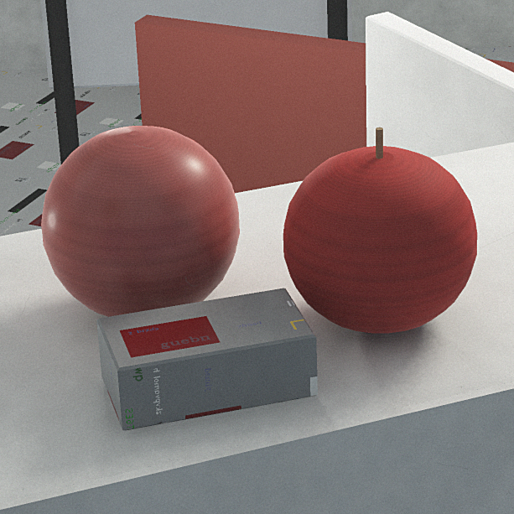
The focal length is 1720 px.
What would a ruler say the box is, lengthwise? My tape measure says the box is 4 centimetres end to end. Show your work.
Physical size ≈ 4.0 cm (your figure)
Answer: 4.0 cm
